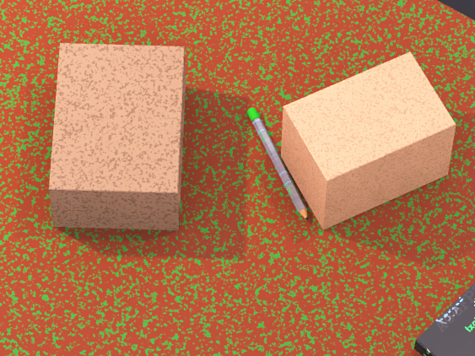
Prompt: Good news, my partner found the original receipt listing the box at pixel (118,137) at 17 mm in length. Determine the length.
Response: About 17 centimetres, going by the photo. Is 17 mm a typo?

